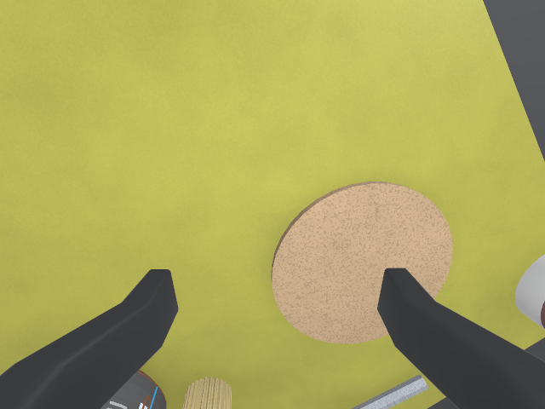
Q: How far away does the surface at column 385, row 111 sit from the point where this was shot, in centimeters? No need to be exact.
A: 11
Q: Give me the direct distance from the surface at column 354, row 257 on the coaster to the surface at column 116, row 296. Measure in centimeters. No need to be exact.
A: 12
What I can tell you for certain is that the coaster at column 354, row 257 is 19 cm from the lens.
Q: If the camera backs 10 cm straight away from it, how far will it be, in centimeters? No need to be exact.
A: 29
